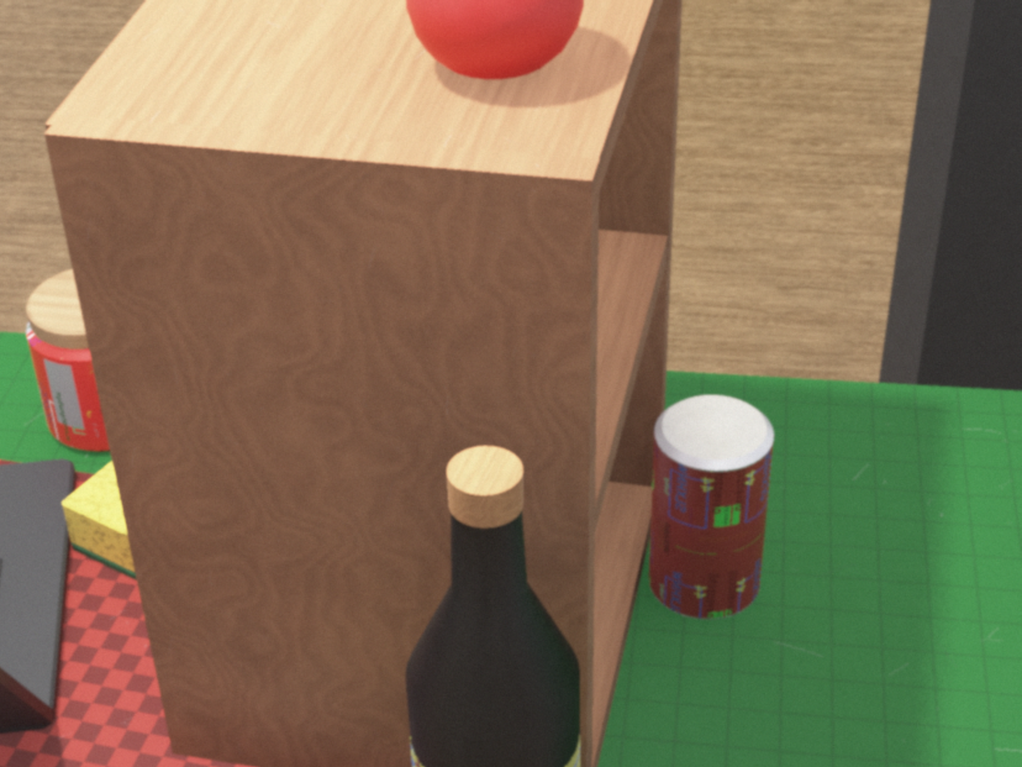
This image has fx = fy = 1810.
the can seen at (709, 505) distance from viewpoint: 100.3 centimetres.
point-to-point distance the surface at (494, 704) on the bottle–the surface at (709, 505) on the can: 29.3 centimetres.
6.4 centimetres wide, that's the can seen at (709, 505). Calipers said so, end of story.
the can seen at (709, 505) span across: 6.4 centimetres.
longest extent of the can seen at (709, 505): 13.2 centimetres.
